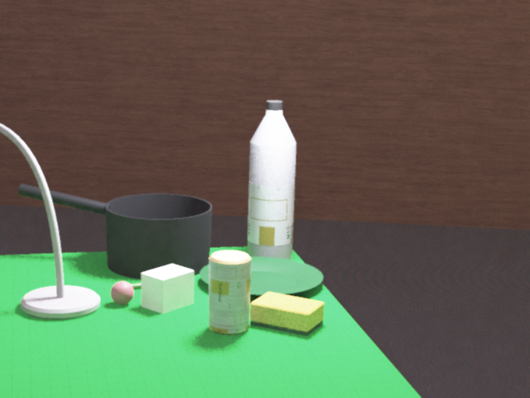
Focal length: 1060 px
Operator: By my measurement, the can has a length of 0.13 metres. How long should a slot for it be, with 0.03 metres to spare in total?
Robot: That comes to 0.16 metres.
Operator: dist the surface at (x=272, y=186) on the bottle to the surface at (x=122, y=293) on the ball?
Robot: It comes to 0.38 metres.
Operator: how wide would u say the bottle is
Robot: 0.08 metres
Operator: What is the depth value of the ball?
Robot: The camera is 1.75 metres from the ball.
